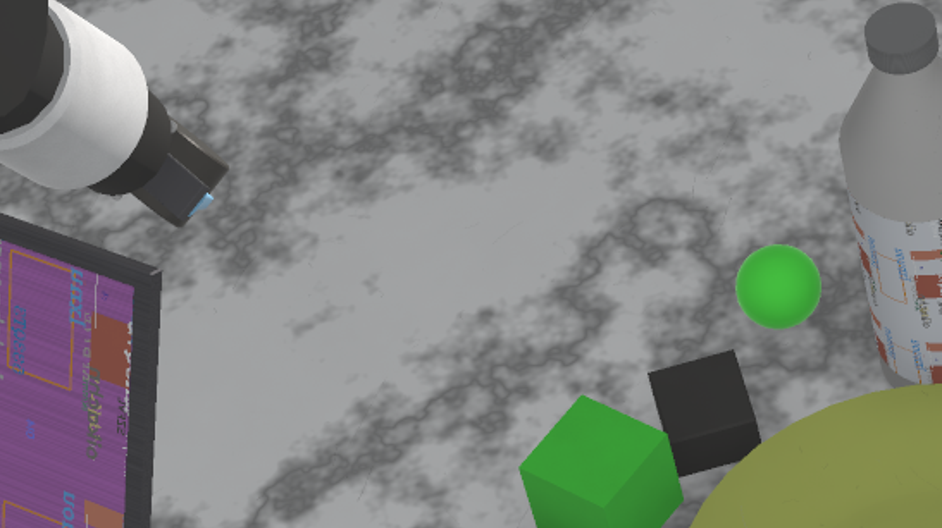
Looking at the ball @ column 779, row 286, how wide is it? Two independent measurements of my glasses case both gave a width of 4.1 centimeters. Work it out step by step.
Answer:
Depth: about 182.5 cm
Edges: (736, 286), (820, 286)
Apparent span = 820 - 736 = 84 px
Focal length: about 3930 px
Physical span = depth * apparent span / focal length = 182.5 * 84 / 3930 = 3.9 cm
